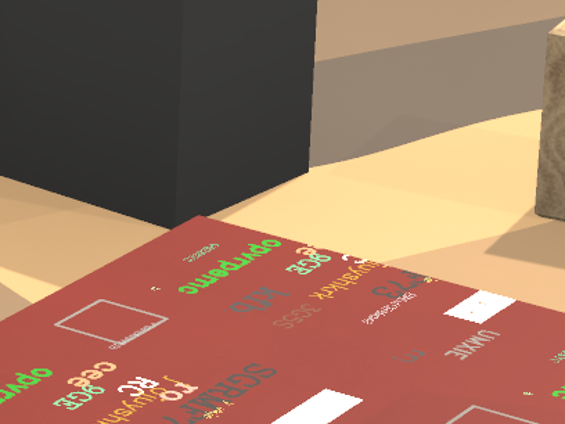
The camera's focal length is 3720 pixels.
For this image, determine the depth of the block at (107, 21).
65.9cm
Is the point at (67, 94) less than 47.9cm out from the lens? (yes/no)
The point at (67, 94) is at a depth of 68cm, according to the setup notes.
No
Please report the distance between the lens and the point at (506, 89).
75.5cm
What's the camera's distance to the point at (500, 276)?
66.1cm
